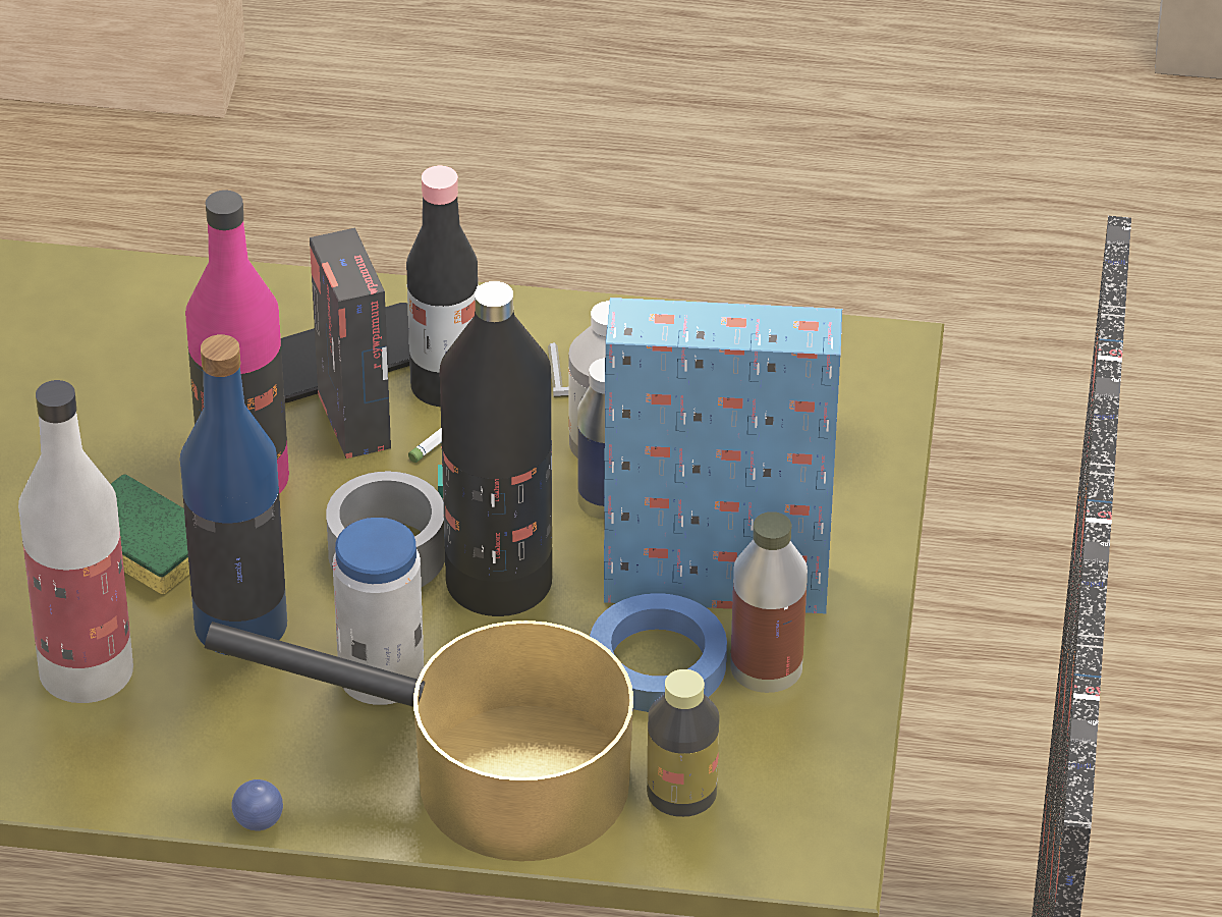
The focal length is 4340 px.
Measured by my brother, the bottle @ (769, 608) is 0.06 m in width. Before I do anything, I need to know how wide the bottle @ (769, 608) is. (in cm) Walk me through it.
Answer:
True size = 6.0 cm (as stated)
No estimate is needed, so the answer is 6.0 cm.
